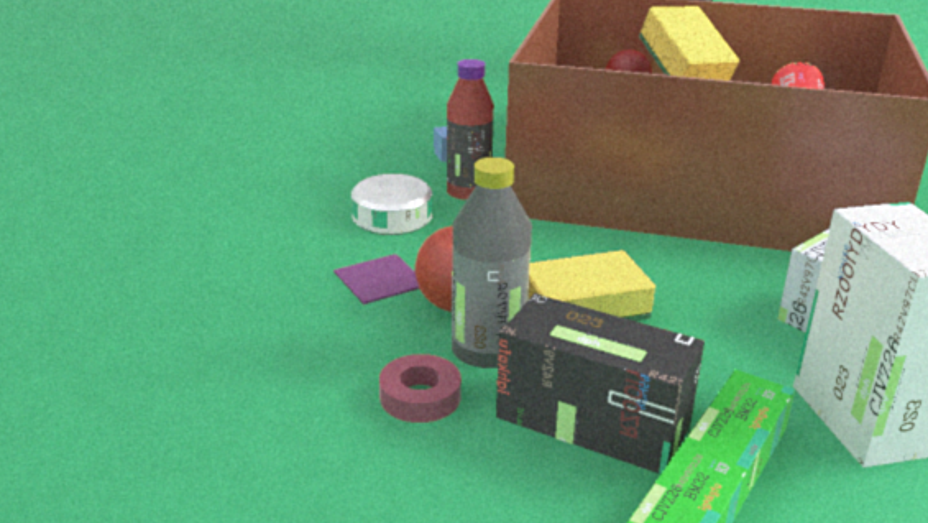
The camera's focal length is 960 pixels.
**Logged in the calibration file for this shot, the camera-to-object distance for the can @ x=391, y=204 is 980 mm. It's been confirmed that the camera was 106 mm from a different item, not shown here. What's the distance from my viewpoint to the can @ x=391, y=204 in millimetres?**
Based on your figure, 980 mm.

